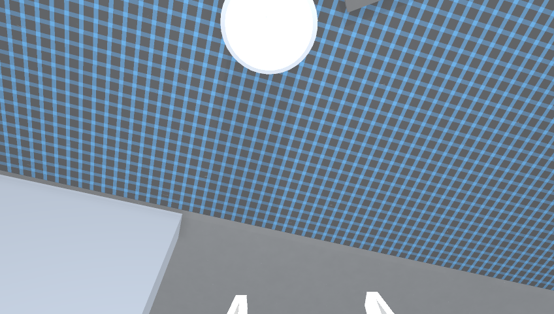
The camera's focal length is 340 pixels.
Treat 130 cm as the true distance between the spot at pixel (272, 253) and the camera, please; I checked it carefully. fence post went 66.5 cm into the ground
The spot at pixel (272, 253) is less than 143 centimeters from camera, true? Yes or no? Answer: yes
